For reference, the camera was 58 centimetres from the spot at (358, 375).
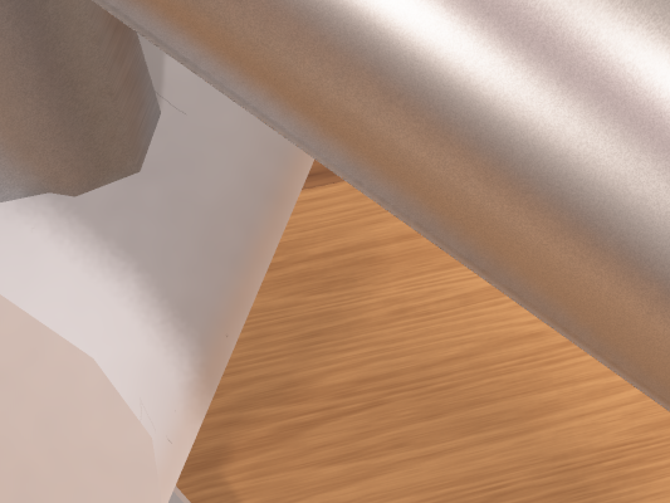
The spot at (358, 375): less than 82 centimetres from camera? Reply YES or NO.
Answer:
YES
